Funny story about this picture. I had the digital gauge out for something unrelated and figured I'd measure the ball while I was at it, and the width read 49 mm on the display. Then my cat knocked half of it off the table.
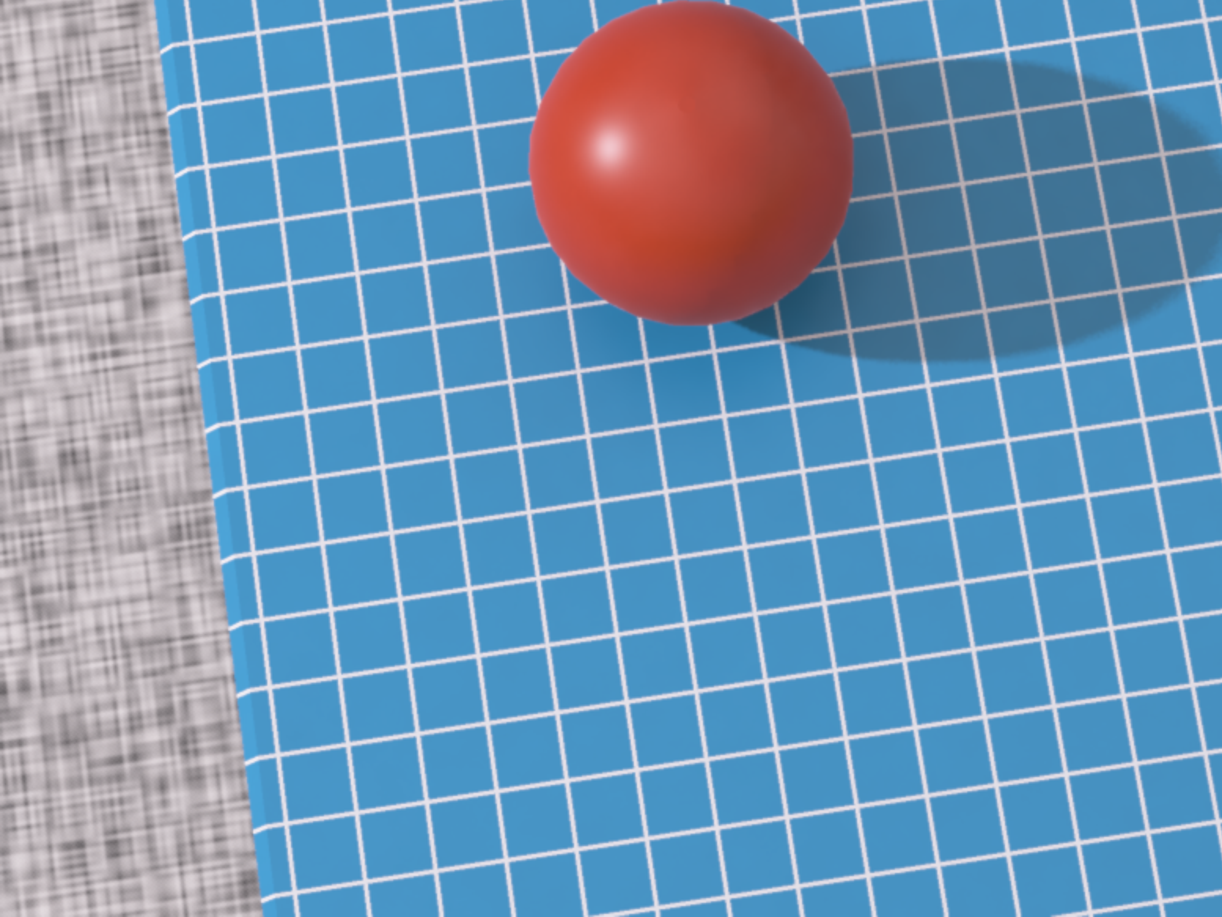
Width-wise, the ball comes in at 49 mm.
